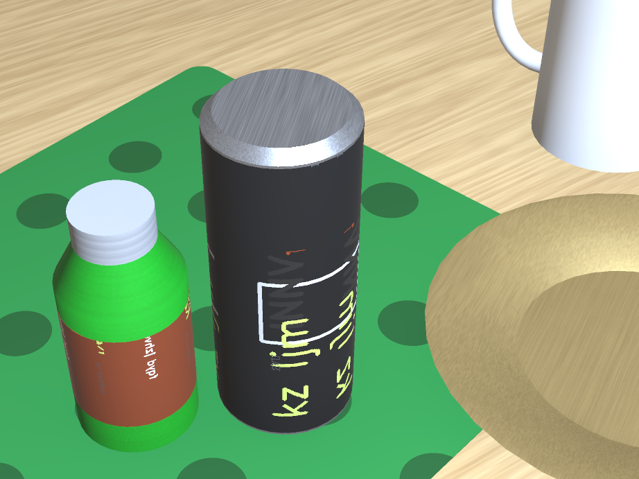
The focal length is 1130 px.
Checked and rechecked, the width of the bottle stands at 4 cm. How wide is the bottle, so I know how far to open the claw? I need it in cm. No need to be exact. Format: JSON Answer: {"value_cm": 4}
